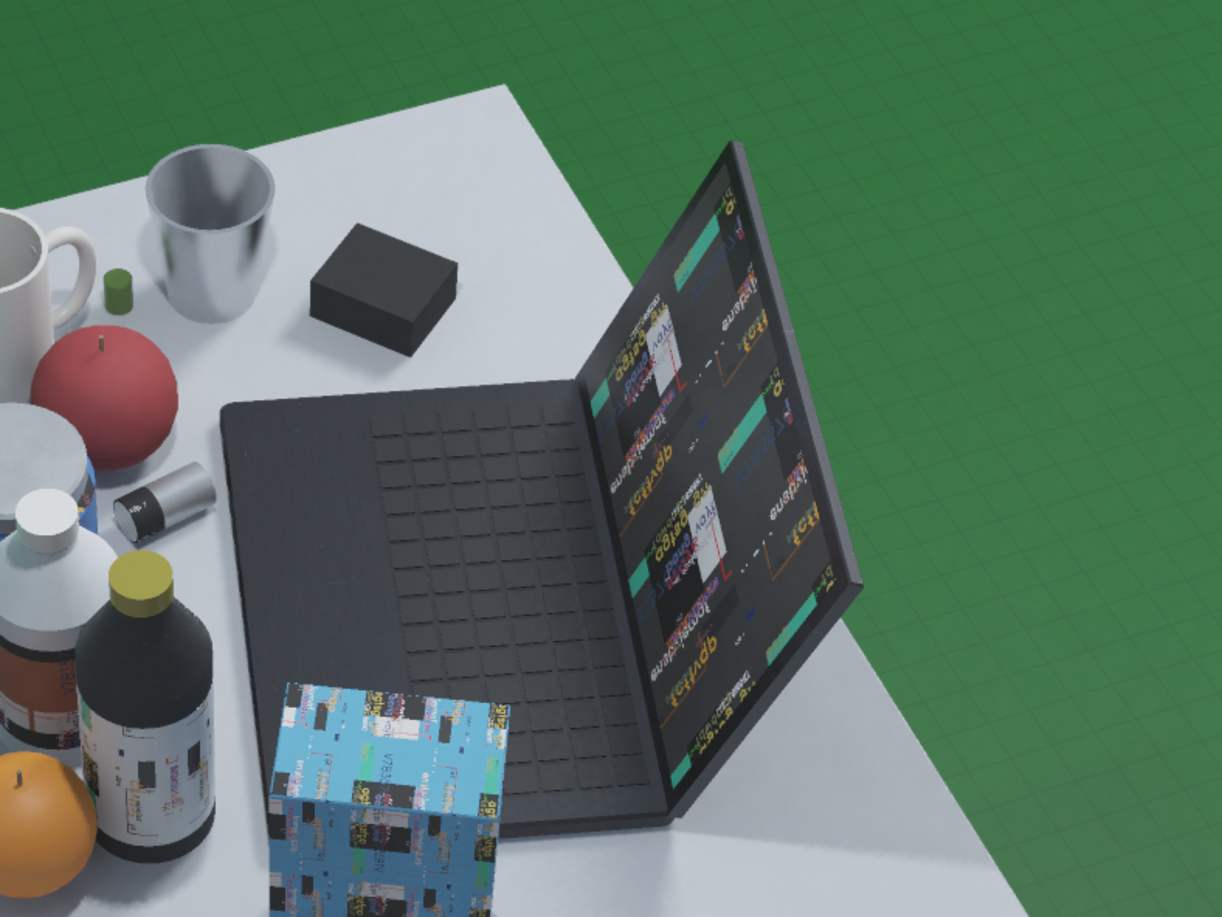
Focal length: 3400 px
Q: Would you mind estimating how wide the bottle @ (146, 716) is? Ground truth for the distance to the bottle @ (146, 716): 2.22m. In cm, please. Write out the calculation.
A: Distance from the camera ≈ 222.0 cm, as given
Edge pixels: (79, 710), (212, 703)
Size in pixels = √((212 - 79)² + (710 - 703)²) = 133 px
Physical size = distance from the camera · size in pixels / focal length = 222.0 · 133 / 3400 = 8.7 cm
